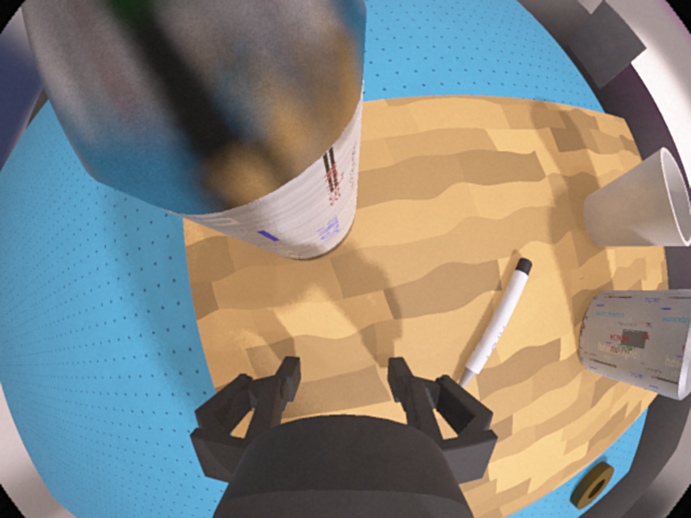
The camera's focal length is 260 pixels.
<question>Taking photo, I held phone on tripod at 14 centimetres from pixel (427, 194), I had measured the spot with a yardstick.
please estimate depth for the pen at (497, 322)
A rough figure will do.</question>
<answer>Depth: 12 centimetres.</answer>
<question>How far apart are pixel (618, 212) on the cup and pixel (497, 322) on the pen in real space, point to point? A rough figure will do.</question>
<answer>I get 12 centimetres.</answer>
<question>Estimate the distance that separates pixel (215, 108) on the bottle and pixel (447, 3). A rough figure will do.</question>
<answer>Straight line: 32 centimetres.</answer>
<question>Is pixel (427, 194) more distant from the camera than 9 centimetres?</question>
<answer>Yes</answer>
